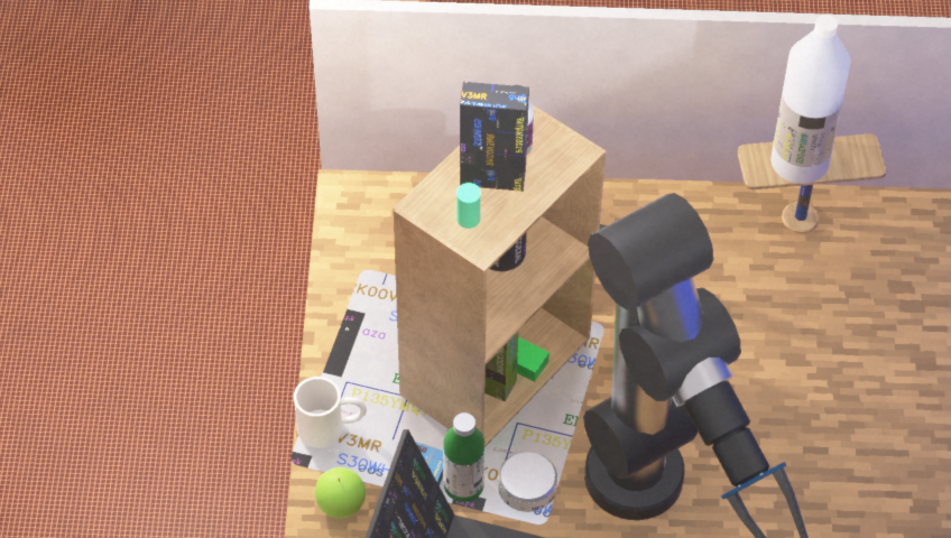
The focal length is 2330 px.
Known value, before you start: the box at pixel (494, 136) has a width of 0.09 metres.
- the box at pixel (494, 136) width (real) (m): 0.09
